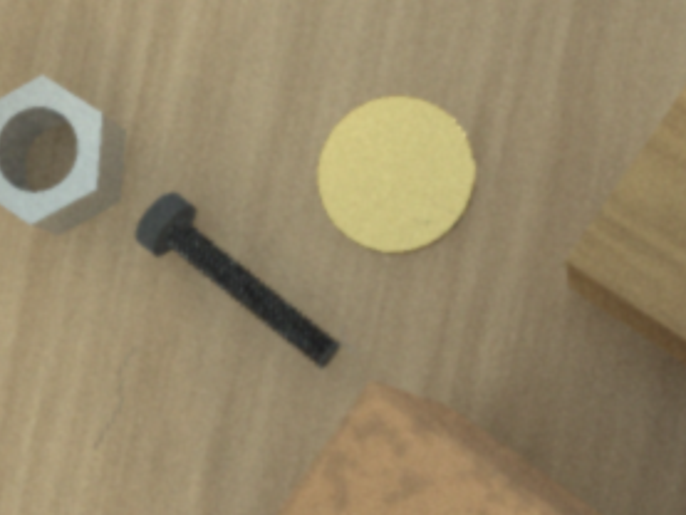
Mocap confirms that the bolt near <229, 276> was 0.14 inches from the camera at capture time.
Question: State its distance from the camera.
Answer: 0.14 inches can't be right. It looks like about 7.3 inches.

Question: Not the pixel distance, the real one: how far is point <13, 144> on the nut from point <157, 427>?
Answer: 1.9 inches

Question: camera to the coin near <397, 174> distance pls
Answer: 7.4 inches

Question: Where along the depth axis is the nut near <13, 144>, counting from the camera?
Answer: 7.8 inches

